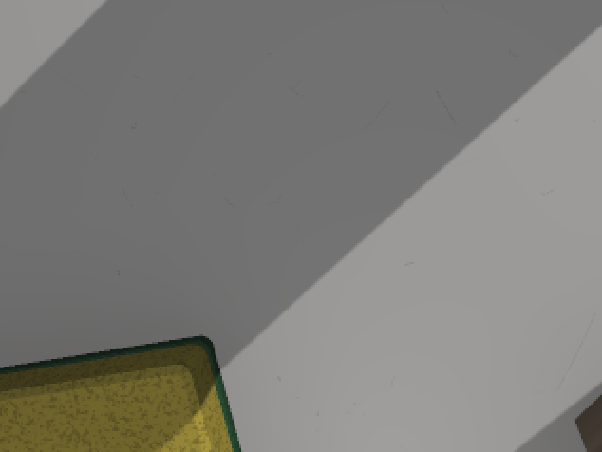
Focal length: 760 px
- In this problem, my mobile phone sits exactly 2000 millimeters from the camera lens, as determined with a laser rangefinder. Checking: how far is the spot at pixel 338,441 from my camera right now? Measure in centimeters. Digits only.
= 23.4
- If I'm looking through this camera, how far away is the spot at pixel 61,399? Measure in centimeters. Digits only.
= 21.7
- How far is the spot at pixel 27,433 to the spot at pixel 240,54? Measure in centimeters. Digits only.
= 12.3
